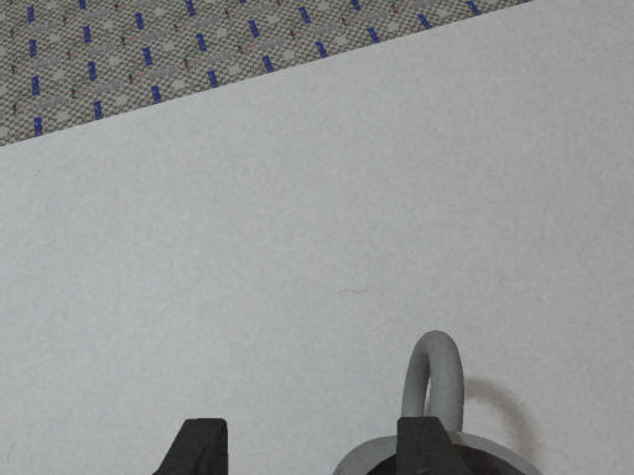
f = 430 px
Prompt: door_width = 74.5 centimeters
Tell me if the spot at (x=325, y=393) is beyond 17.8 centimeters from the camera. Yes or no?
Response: yes

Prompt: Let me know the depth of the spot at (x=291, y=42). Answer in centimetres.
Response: 160.4

